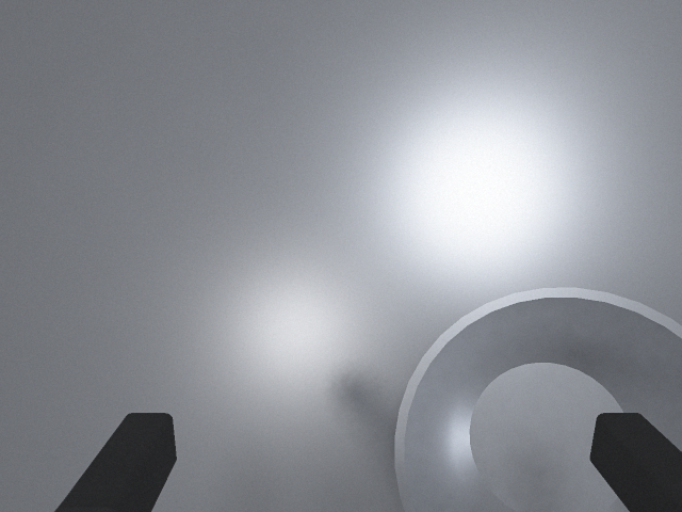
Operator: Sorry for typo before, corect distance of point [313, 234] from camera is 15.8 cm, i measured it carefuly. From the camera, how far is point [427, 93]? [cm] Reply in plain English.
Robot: The distance from the camera to point [427, 93] is 15.7 cm.
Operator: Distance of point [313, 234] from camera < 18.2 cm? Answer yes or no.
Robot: yes
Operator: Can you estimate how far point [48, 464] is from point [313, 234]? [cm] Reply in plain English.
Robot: Measured in 3D, the distance from point [313, 234] to point [48, 464] is 12.6 cm.
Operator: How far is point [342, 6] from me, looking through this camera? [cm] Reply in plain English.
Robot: Seen from the camera, point [342, 6] lies at a depth of 16.9 cm.
